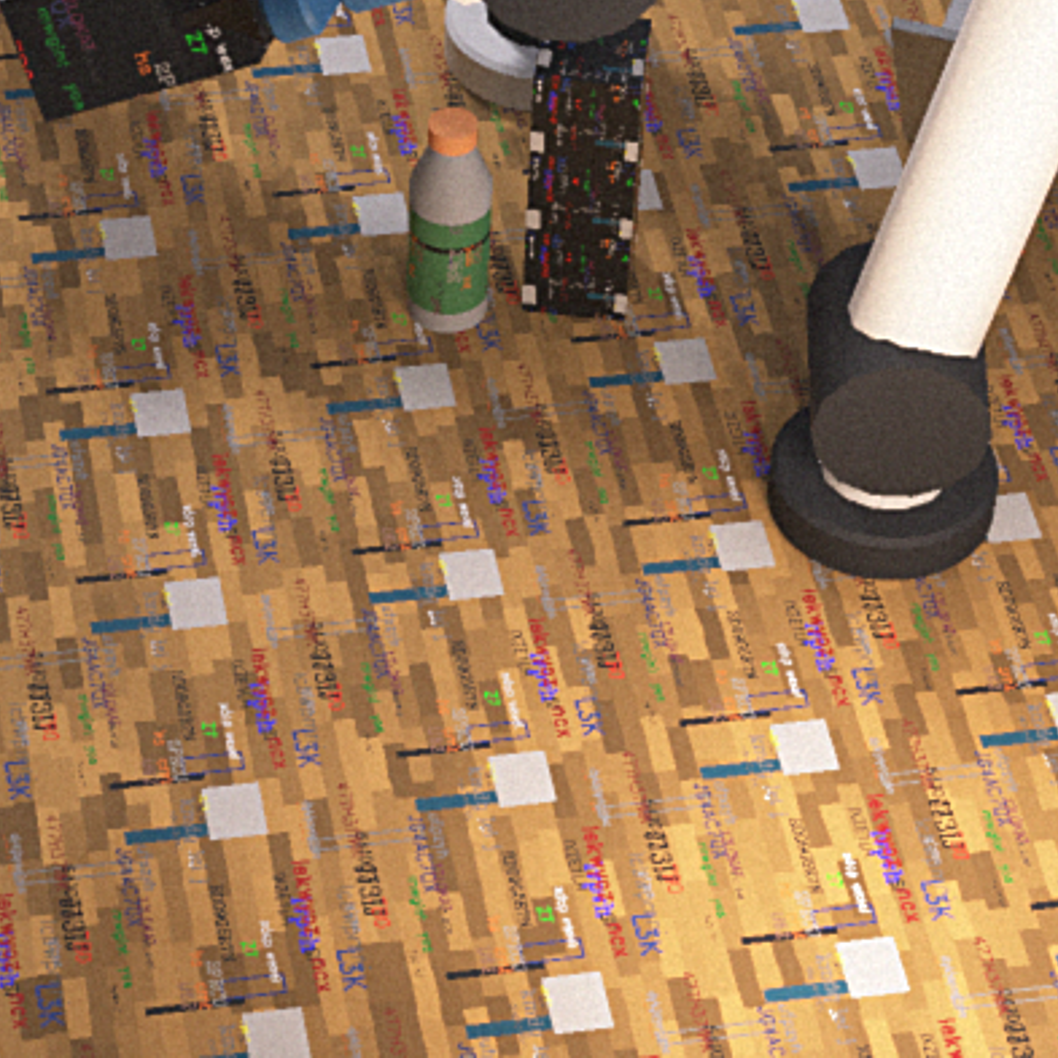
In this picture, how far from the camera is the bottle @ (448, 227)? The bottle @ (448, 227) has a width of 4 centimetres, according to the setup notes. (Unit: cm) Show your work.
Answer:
Real size ≈ 4.0 cm (your figure)
Opposite edges: (411, 218), (489, 222)
Apparent size = √((489 - 411)² + (222 - 218)²) = 78 px
Focal length ≈ 4560 px
Depth = focal length · real size / apparent size = 4560 · 4.0 / 78 = 233.8 cm
